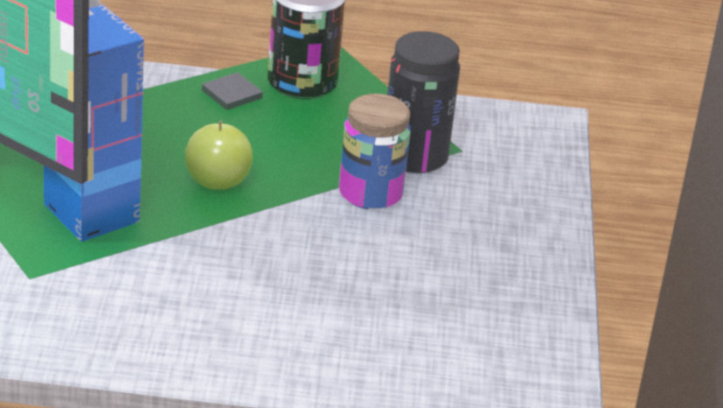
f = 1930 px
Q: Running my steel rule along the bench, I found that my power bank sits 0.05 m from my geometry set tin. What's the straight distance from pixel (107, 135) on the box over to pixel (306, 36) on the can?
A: 0.31 m
